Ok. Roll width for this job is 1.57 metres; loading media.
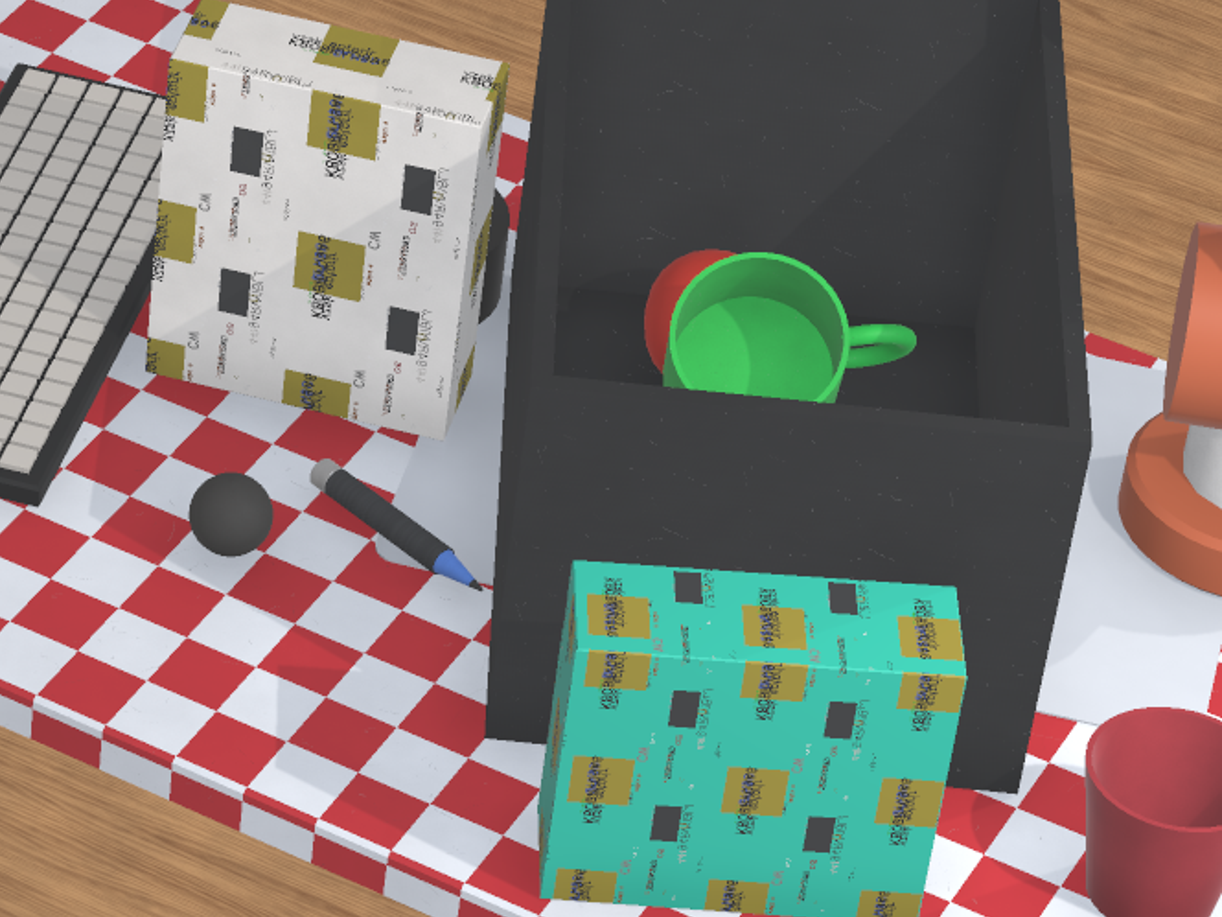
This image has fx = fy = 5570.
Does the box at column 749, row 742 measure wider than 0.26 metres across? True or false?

False.

